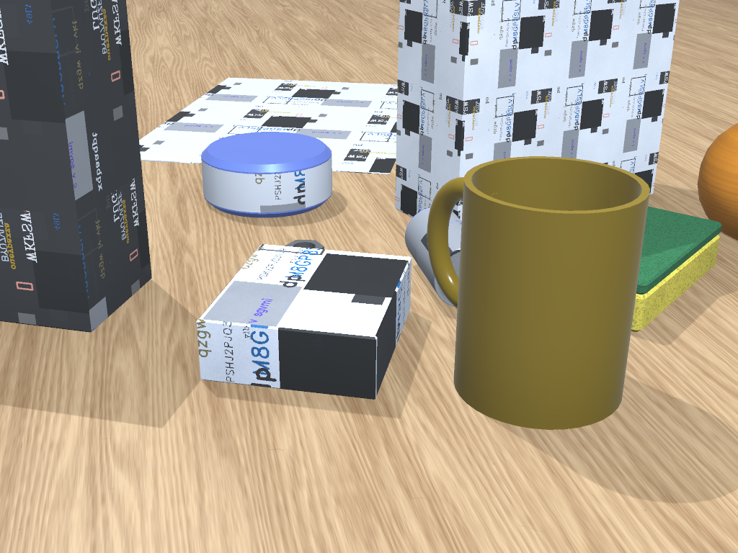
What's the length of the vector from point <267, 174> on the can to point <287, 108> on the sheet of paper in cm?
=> 29.3 centimetres.
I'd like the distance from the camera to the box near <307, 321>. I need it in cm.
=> 39.5 centimetres.
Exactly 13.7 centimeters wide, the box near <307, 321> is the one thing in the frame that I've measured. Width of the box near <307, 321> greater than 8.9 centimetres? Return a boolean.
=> True
